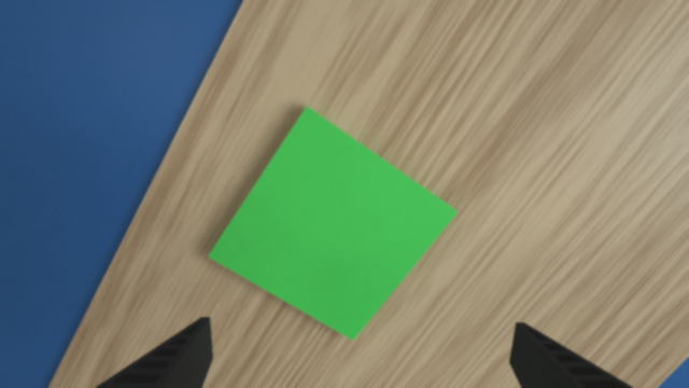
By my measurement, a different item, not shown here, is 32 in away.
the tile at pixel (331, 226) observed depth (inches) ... 7.8
